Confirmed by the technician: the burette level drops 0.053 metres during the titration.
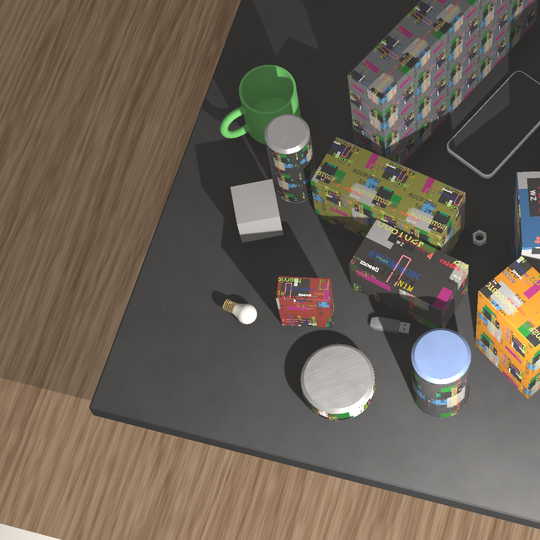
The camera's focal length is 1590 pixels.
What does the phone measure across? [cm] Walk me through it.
Depth: about 199.1 cm
Edges: (483, 106), (523, 143)
Apparent size = sqrt((523 - 483)^2 + (143 - 106)^2) = 54 px
Physical size = depth * apparent size / focal length = 199.1 * 54 / 1590 = 6.8 cm
